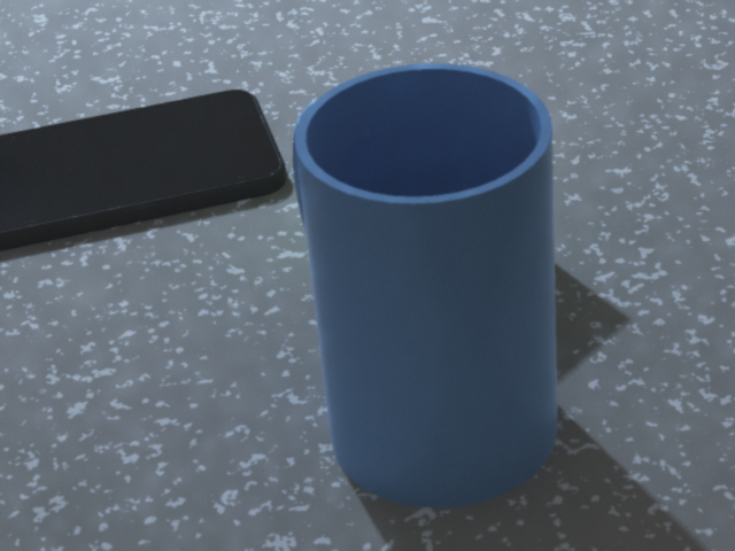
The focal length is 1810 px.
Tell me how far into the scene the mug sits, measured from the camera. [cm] Estimated at 49 cm.
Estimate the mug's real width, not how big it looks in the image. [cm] Around 6.9 cm across.
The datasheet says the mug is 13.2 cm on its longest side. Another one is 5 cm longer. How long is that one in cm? That would be 18.2 cm.
